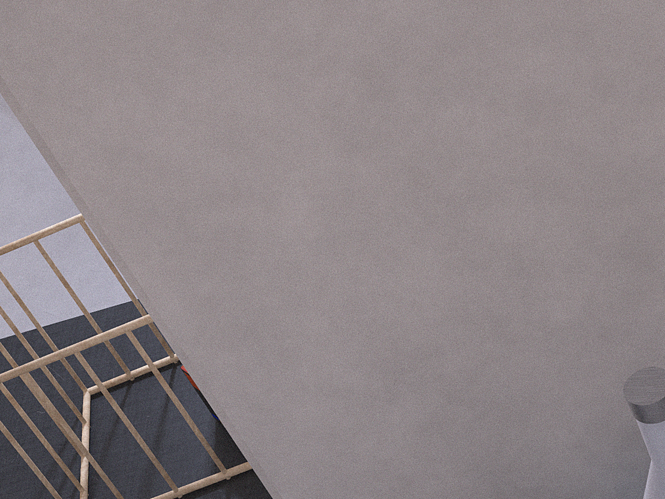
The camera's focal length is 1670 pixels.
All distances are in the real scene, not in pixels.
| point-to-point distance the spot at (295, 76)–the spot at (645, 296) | 27.2 cm |
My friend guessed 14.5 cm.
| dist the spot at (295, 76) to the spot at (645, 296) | 27.2 cm |
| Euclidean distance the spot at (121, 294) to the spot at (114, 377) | 124.6 cm |
